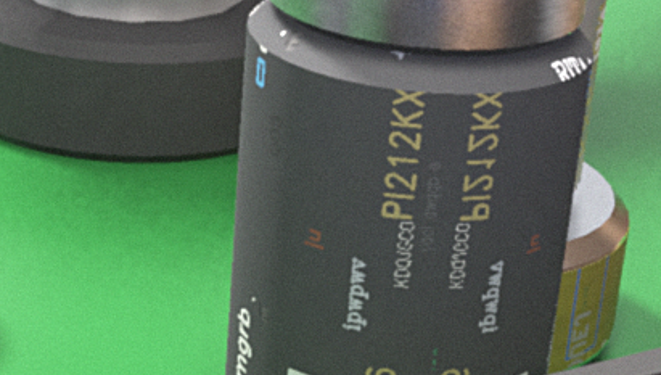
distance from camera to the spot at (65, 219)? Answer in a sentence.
It's about 19.1 inches away.
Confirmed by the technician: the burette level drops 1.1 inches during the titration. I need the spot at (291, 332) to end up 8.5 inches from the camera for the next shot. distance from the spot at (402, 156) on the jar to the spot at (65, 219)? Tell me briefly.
Just about 7.3 inches.
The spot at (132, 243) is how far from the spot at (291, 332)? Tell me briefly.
approx 5.6 inches
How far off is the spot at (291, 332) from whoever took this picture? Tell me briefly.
13.4 inches from the camera.
